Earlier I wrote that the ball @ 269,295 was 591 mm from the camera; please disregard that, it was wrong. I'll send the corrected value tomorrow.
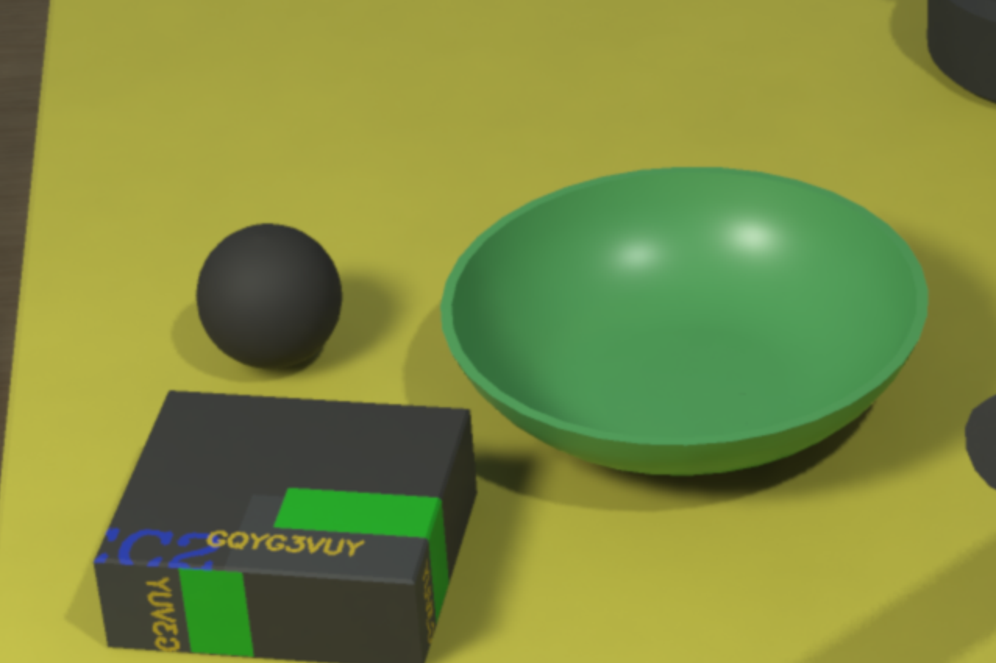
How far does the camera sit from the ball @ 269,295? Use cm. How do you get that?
True size ≈ 3.9 cm
Edges: (217, 244), (320, 347)
Size in pixels = √((320 − 217)² + (347 − 244)²) = 146 px
Focal length ≈ 3420 px
Depth = focal length × true size / size in pixels = 3420 × 3.9 / 146 = 91.4 cm
